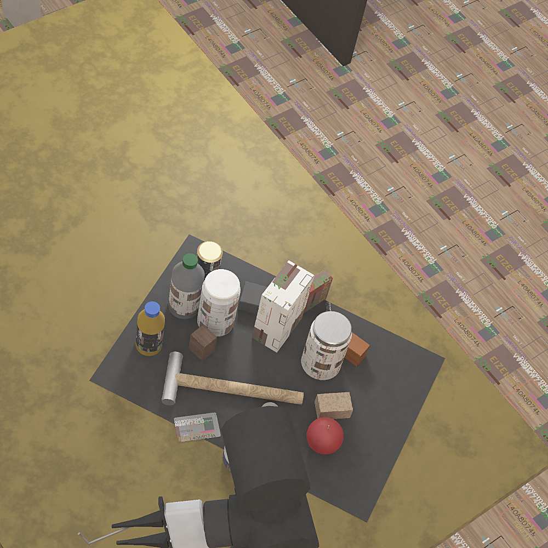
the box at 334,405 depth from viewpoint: 2.44 metres
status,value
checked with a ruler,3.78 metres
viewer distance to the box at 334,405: 3.78 metres
